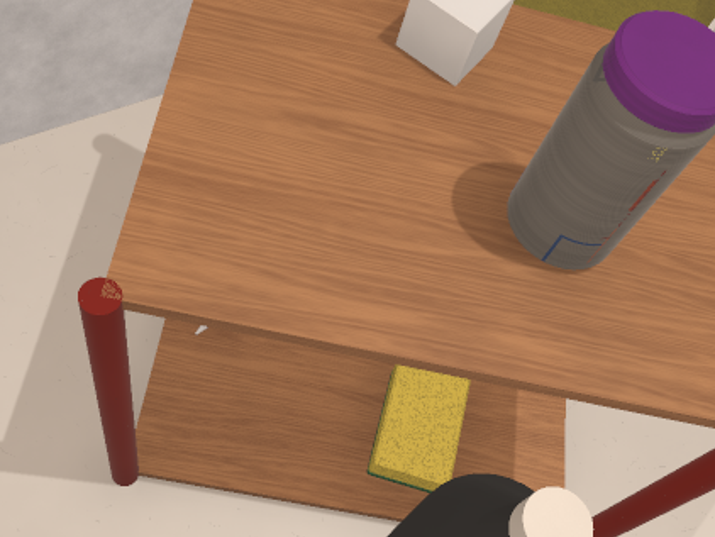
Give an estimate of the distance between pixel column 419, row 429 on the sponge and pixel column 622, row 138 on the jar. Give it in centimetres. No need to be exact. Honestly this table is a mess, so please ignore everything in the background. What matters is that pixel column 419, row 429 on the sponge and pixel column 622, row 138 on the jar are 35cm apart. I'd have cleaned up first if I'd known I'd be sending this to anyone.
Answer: 35cm
